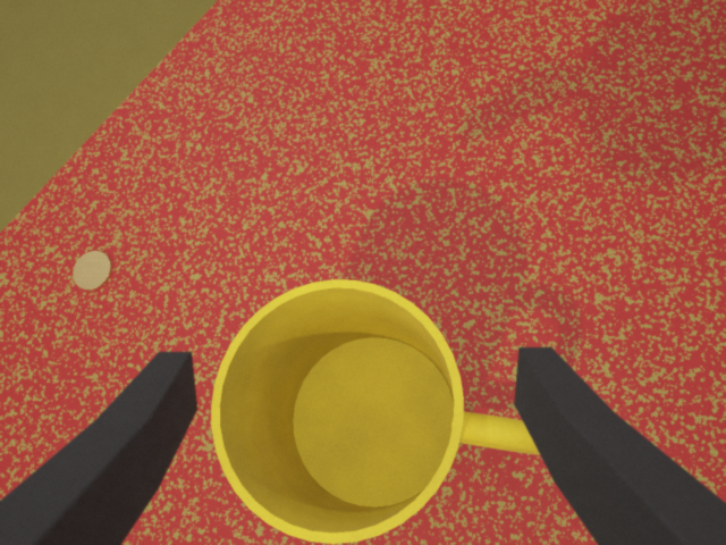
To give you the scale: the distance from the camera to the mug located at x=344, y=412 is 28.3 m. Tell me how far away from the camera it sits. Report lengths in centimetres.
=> I think there's been a mix-up: it looks like 28.3 cm, not 28.3 m.
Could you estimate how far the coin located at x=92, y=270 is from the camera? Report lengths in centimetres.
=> The depth is 33.2 cm.
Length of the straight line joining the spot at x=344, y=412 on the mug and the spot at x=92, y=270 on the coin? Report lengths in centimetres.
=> Somewhere around 17 cm.
